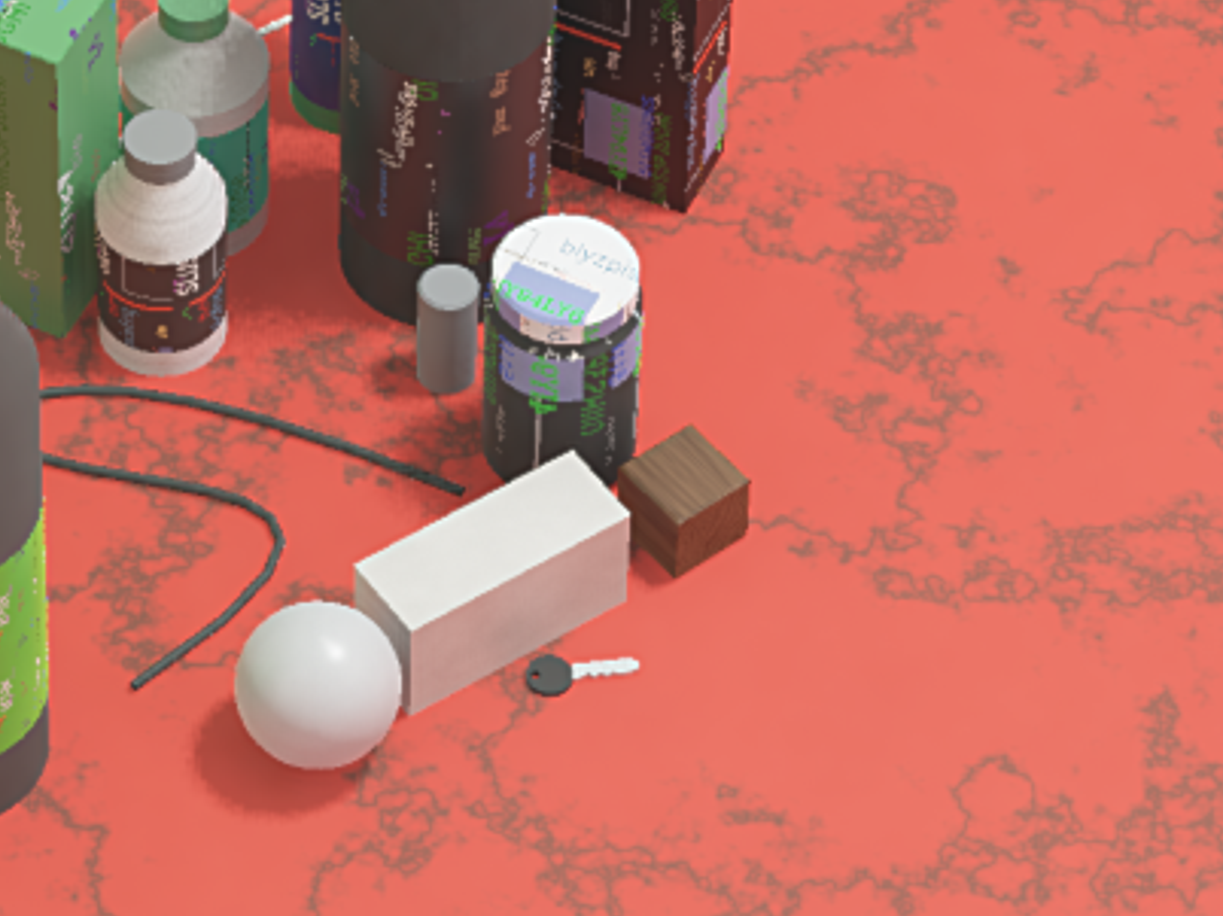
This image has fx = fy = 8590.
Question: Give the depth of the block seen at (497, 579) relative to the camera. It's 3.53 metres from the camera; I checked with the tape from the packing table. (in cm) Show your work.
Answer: Depth ≈ 353.0 cm, as given
No estimate is needed, so the answer is 353.0 cm.
